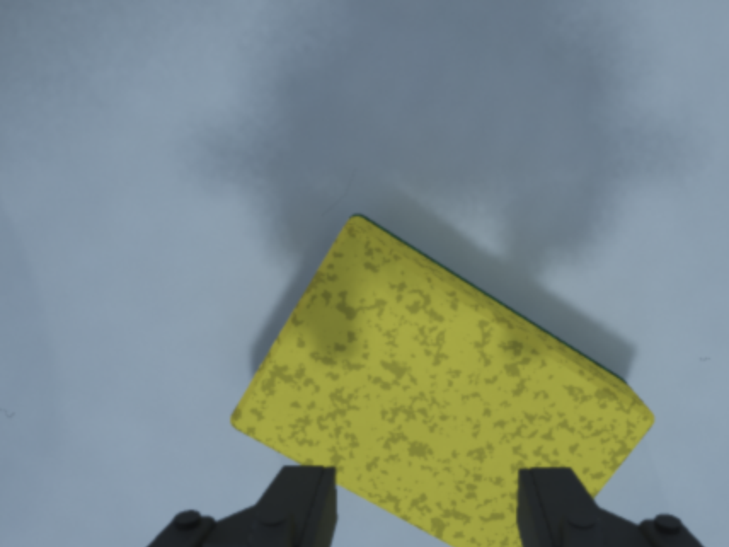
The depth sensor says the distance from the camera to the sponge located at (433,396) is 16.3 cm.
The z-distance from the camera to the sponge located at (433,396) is 16.3 cm.
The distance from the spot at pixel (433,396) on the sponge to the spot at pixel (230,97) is 9 cm.
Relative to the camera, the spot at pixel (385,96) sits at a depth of 17.5 cm.
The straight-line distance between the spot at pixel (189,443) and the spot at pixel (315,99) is 10.3 cm.
